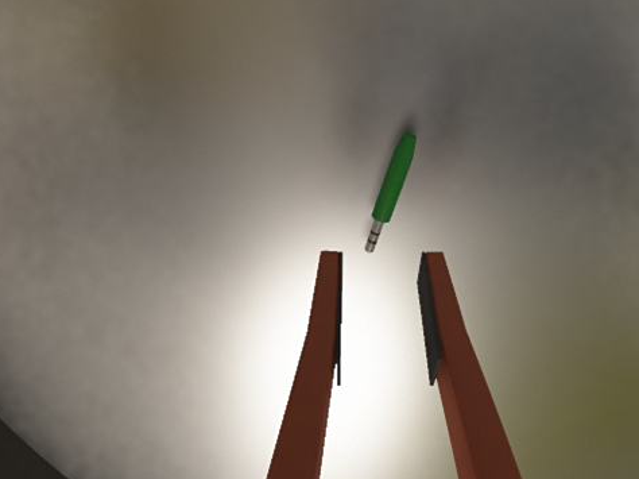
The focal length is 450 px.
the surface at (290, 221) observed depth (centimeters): 16.2
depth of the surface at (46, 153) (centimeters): 16.1
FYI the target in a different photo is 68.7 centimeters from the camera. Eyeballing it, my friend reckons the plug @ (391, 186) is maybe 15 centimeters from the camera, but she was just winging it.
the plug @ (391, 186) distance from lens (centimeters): 14.3
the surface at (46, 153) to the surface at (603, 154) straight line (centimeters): 21.6
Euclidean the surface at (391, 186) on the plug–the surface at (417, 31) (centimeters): 5
